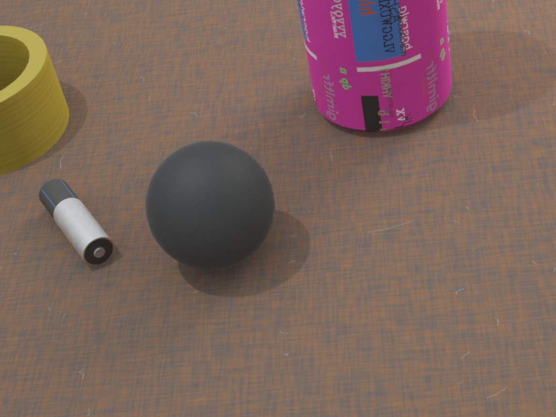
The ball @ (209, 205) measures 6.5 centimeters across.
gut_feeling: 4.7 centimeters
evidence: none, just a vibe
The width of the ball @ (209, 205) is 6.5 centimeters.
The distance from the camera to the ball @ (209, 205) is 52.6 centimeters.
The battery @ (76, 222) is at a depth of 59.1 centimeters.
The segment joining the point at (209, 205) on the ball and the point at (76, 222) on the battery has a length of 10.1 centimeters.
